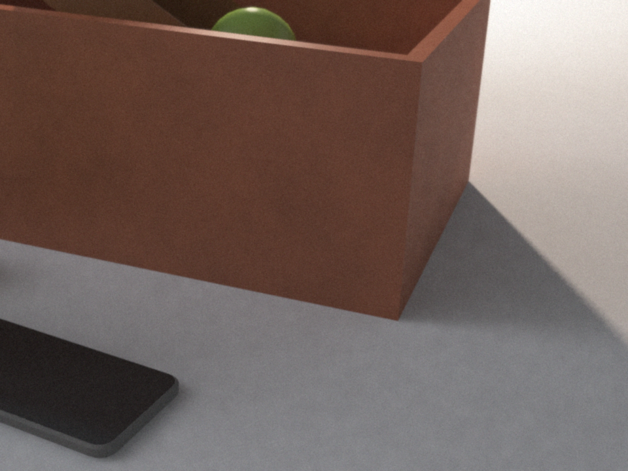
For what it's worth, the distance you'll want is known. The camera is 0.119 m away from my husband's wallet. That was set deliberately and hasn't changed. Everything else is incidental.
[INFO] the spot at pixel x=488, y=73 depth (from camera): 1.139 m
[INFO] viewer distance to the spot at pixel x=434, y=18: 0.757 m
